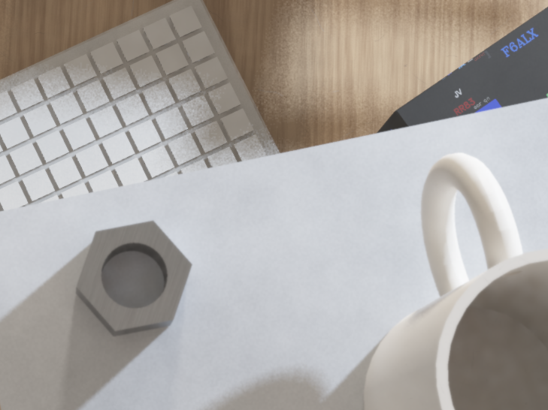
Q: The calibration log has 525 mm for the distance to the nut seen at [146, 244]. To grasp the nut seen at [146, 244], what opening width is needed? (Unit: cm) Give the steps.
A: Distance = 52.5 cm (as stated)
Edges: (85, 261), (181, 295)
Apparent span = sqrt((181 - 85)^2 + (295 - 261)^2) = 102 px
Focal length ≈ 1680 px
Physical span = distance * apparent span / focal length = 52.5 * 102 / 1680 = 3.2 cm
